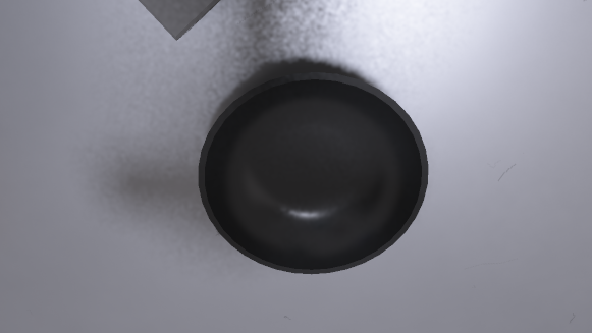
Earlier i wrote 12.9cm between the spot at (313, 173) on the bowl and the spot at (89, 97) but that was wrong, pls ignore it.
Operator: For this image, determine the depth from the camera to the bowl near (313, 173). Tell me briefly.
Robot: Around 22.5cm.
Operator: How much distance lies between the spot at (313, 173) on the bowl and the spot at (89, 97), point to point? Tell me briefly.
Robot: Just about 11.7cm.
